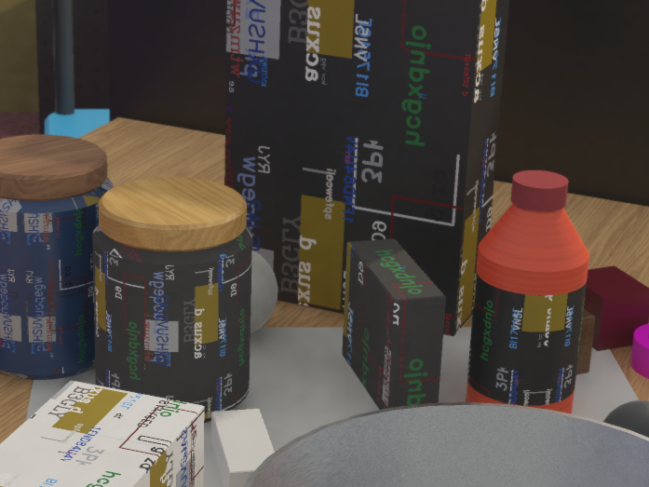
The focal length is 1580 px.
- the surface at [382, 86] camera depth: 95 cm
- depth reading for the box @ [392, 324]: 86 cm
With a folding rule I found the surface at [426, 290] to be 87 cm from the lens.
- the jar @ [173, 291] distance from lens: 83 cm
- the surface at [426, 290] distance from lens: 87 cm
